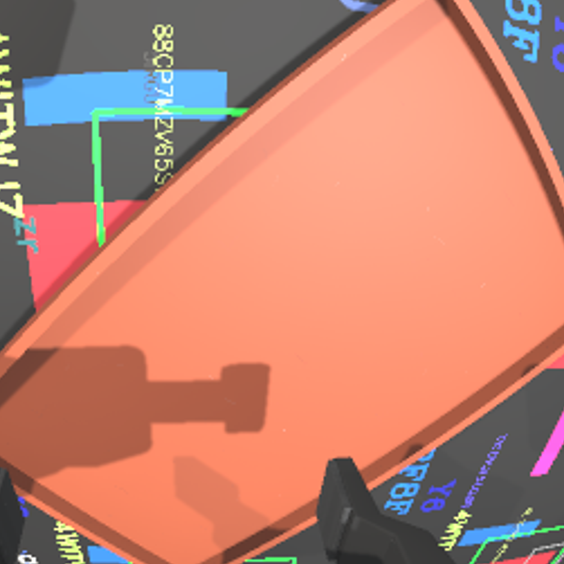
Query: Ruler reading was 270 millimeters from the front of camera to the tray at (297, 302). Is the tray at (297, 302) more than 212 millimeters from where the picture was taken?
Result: yes
